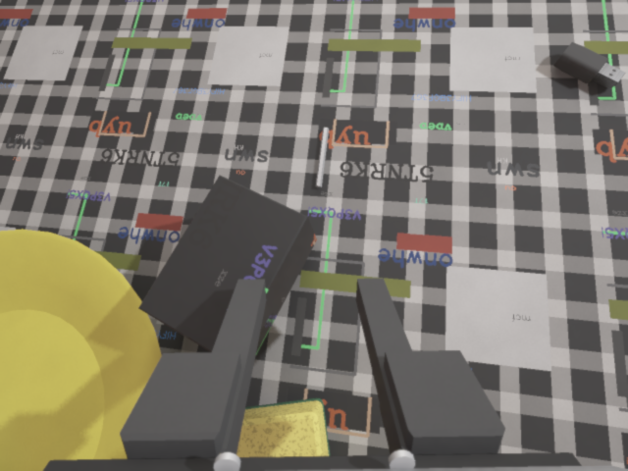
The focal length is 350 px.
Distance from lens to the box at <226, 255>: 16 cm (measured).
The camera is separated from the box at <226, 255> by 16 cm.
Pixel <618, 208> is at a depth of 19 cm.
